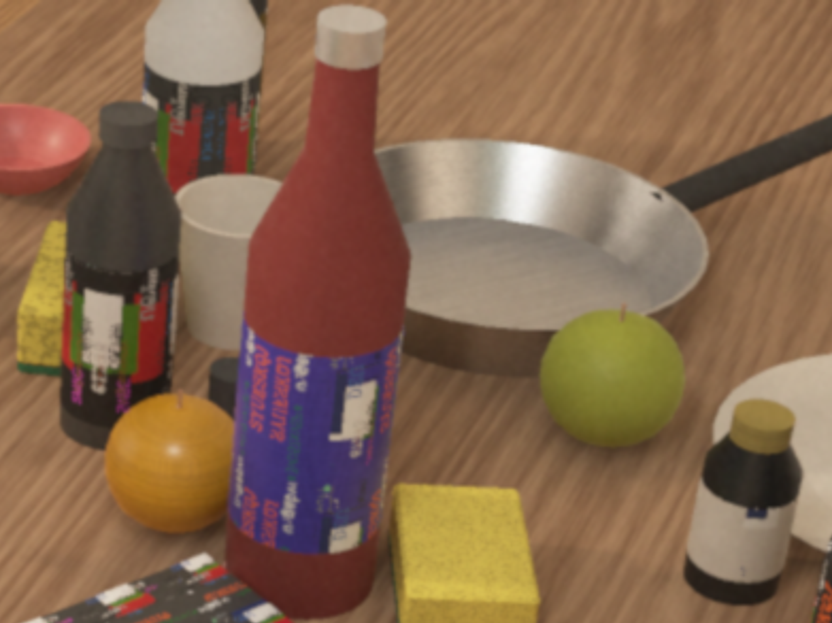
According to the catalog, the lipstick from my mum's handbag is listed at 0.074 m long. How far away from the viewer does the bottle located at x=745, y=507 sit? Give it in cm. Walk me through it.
Actual span ≈ 10.5 cm
Edge pixels: (726, 602), (767, 400)
Apparent span = √((767 - 726)² + (602 - 400)²) = 206 px
Focal length ≈ 2640 px
Depth = focal length · actual span / apparent span = 2640 · 10.5 / 206 = 134.6 cm
